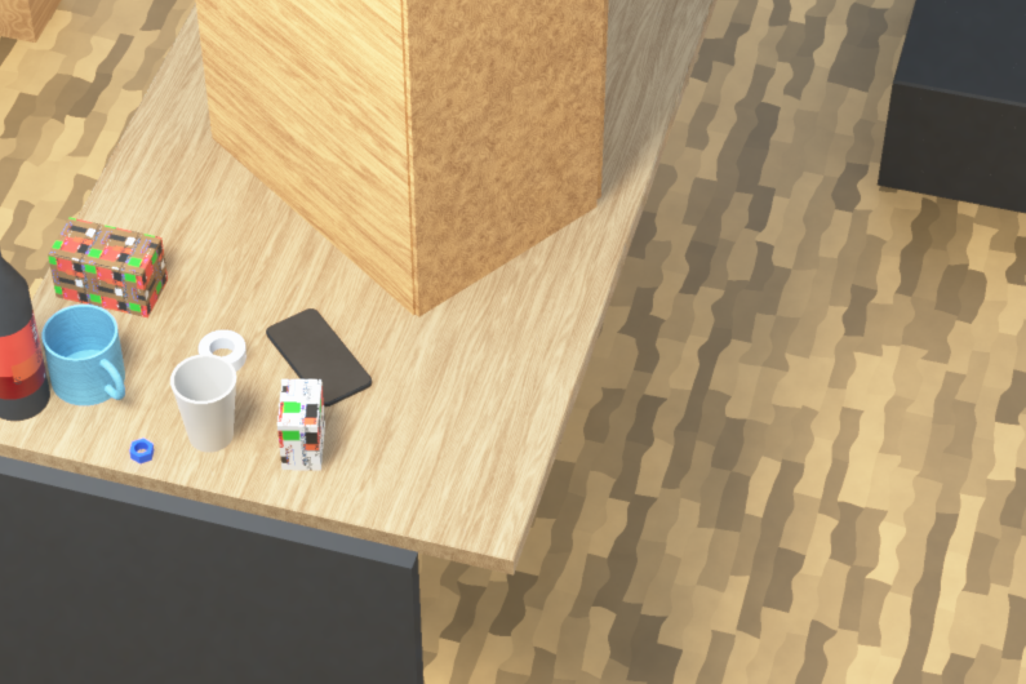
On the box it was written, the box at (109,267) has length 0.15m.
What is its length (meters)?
0.15m

